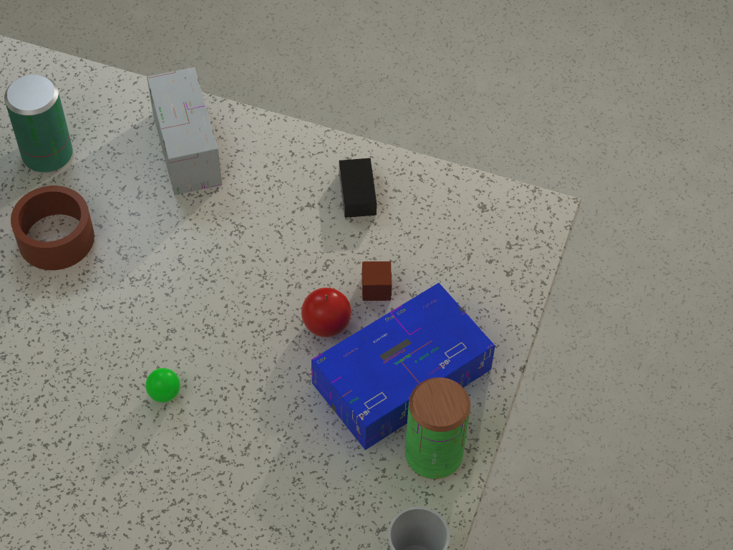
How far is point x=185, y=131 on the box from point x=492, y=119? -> About 1.2 meters.
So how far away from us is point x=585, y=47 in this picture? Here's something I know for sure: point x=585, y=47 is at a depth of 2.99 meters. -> 2.99 meters.
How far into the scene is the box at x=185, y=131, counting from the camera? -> About 1.79 meters.
